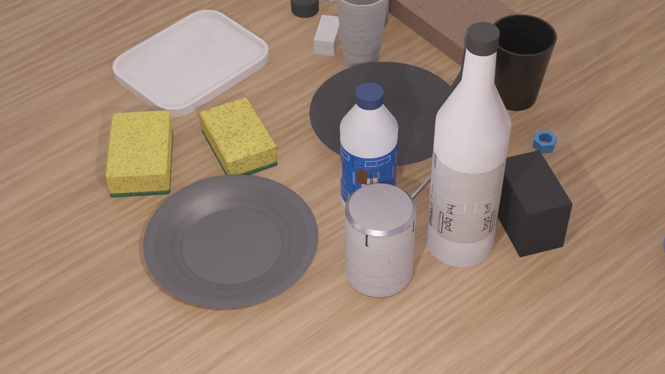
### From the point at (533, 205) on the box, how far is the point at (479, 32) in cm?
Around 24 cm.

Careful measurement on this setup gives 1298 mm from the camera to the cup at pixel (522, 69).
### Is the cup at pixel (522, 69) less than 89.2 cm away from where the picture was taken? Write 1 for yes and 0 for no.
0

